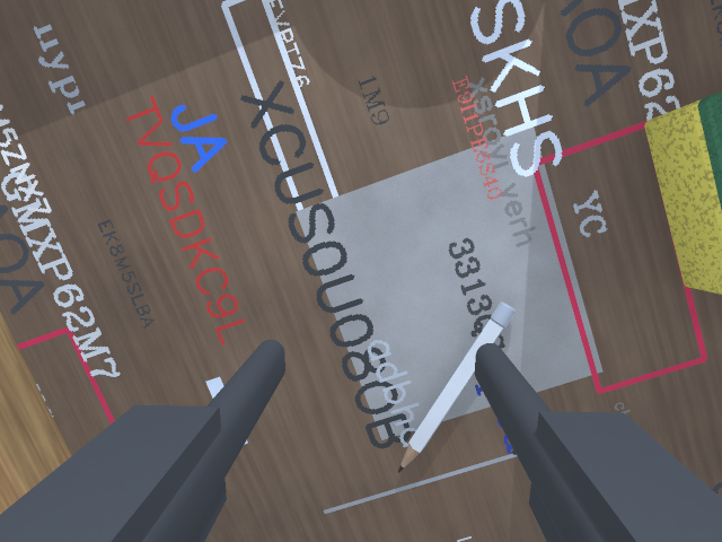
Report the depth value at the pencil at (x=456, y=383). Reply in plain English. 19.2 cm, roughly.
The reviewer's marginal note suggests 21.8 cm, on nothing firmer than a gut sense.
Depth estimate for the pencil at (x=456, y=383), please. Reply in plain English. The camera is 19.2 cm from the pencil at (x=456, y=383).
